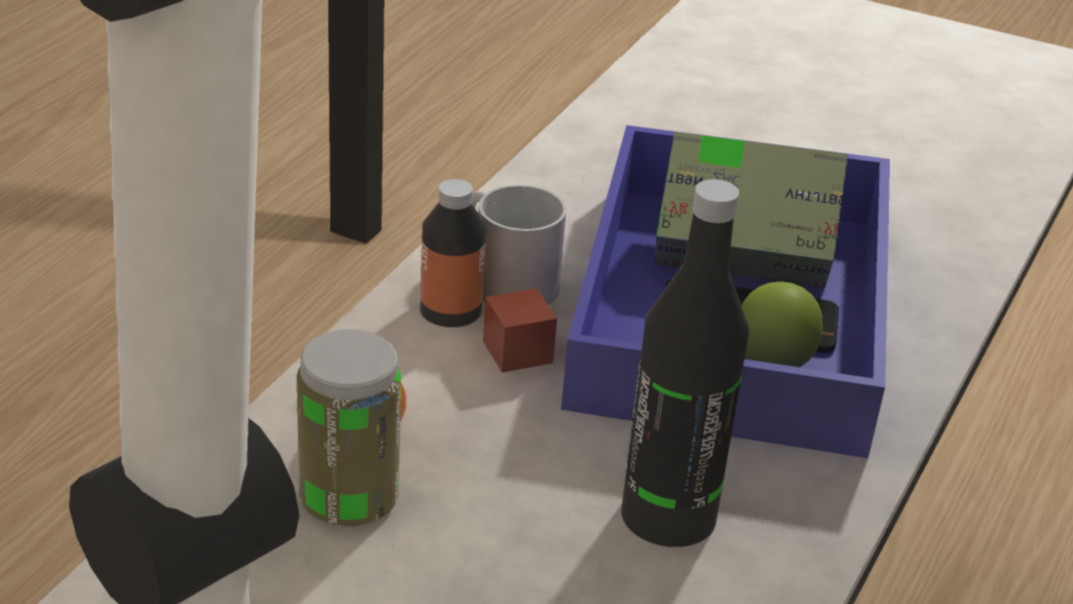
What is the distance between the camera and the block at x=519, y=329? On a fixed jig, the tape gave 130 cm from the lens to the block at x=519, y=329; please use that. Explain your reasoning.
Distance ≈ 130.0 cm (given)
Answer: 130.0 cm
